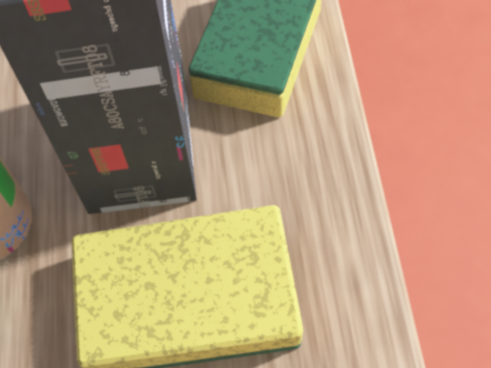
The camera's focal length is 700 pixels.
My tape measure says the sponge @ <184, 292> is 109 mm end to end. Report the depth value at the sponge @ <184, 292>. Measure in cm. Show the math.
Real span = 10.9 cm (given)
Edge pixels: (75, 307), (292, 276)
Span in the image = √((292 − 75)² + (307 − 276)²) = 219 px
Depth = focal length × real span ÷ span in the image = 700 × 10.9 ÷ 219 = 34.8 cm
